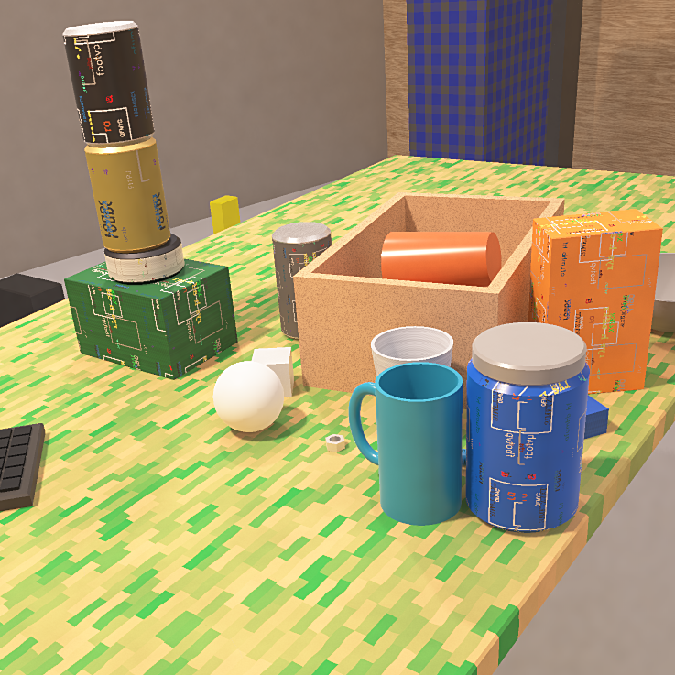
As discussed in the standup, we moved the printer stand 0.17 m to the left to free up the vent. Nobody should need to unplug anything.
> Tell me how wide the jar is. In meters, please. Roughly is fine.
0.08 m
